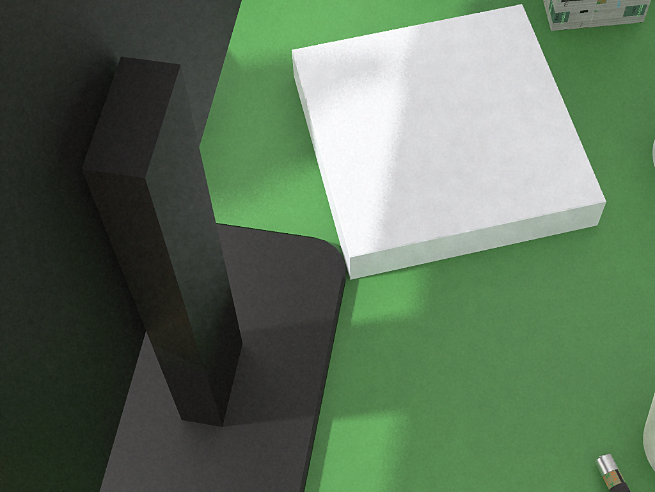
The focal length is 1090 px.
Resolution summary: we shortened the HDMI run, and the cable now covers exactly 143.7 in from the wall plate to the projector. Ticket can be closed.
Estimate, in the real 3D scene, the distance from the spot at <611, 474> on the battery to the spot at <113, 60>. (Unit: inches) Approximately 14.7 in
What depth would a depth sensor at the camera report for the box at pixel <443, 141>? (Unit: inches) Approximately 28.3 in
